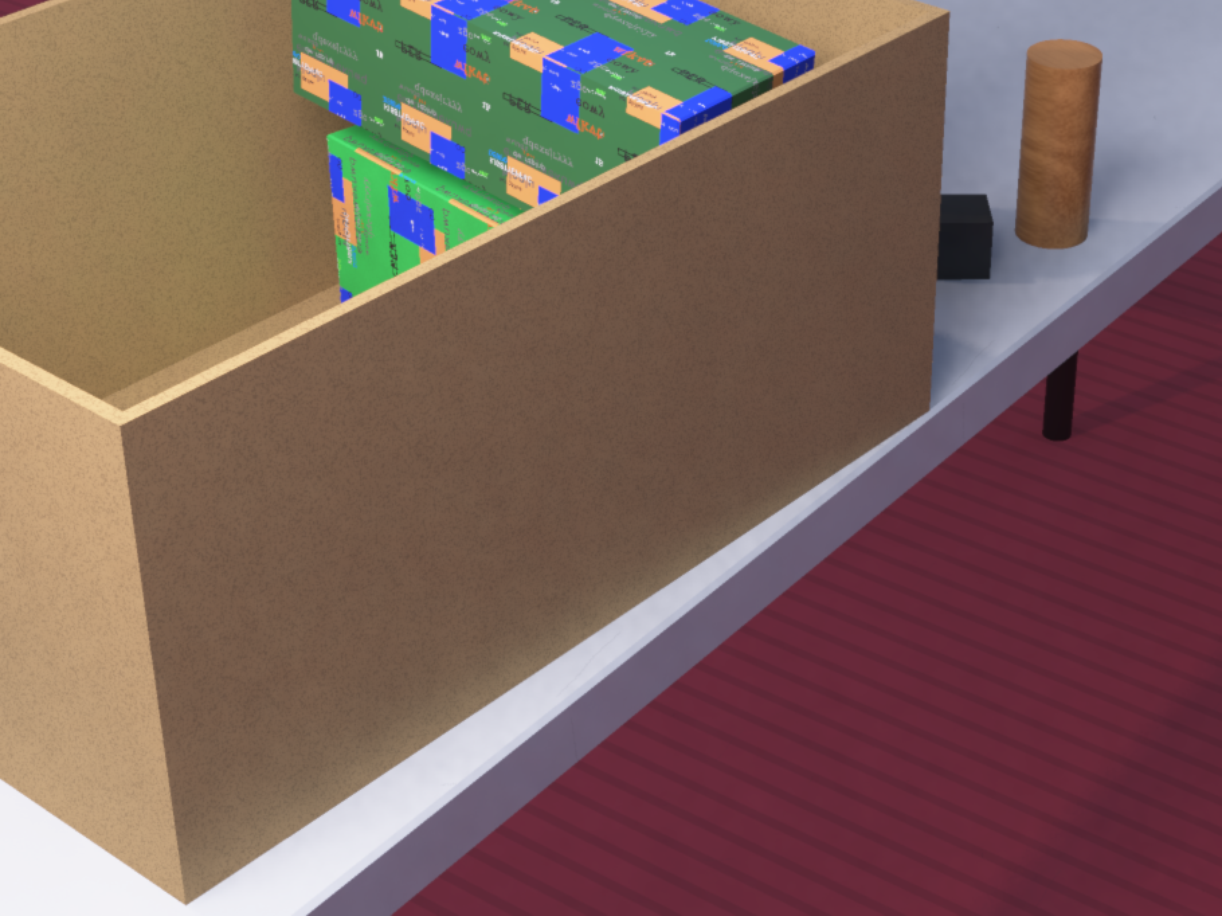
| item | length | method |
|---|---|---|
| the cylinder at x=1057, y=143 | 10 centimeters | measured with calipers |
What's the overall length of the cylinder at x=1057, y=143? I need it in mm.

100 millimeters

